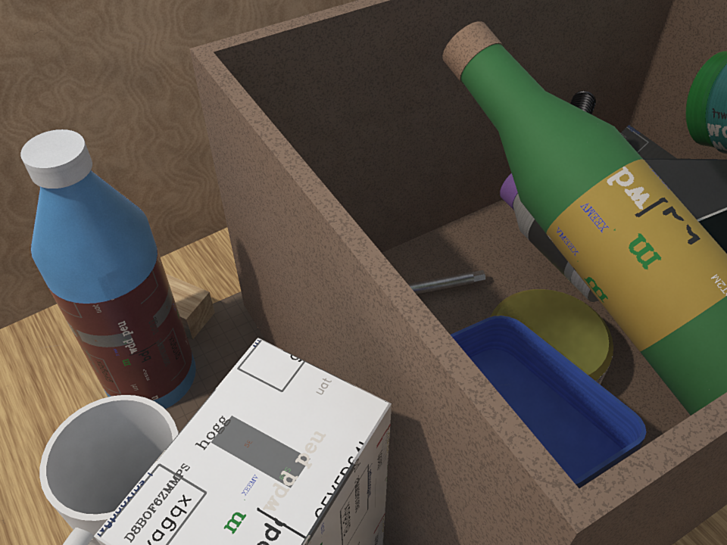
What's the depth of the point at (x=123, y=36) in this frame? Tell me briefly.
Its depth is about 30.7 inches.
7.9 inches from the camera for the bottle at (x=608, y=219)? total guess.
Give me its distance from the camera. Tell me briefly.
Somewhere near 12.6 inches.
